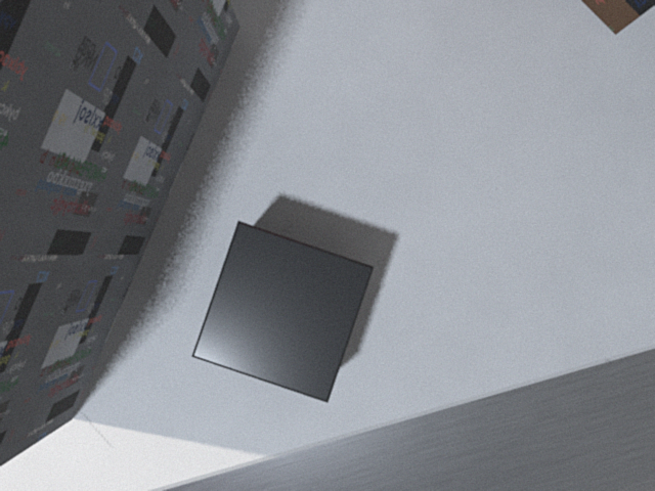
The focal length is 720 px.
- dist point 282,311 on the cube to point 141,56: 8.7 cm
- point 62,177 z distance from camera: 16.6 cm
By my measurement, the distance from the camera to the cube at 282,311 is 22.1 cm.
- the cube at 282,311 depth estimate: 22.1 cm
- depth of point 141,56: 18 cm
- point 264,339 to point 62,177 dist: 8.3 cm
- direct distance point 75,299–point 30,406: 3.4 cm
